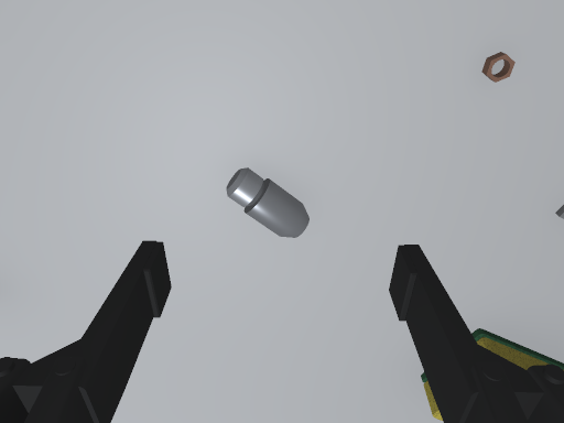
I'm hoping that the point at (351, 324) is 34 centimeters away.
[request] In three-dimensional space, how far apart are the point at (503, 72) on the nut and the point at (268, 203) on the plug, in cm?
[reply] 11.4
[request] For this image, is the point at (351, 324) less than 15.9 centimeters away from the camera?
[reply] No.
